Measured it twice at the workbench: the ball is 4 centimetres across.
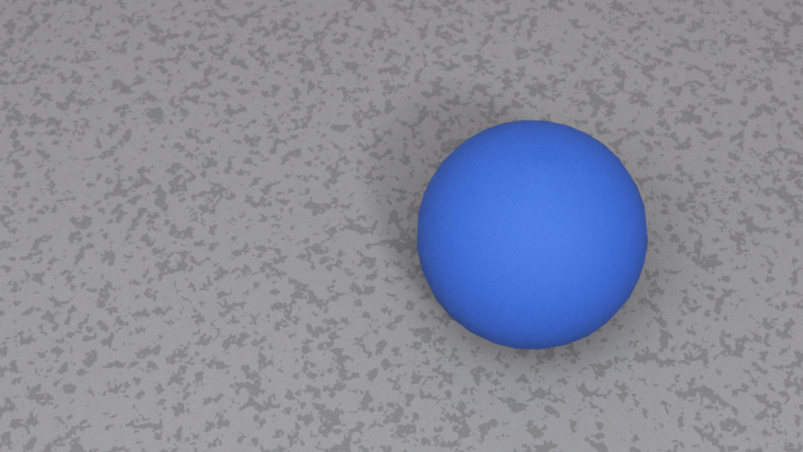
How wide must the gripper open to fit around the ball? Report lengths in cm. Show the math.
Real span: about 4.0 cm, as given
Answer: 4.0 cm
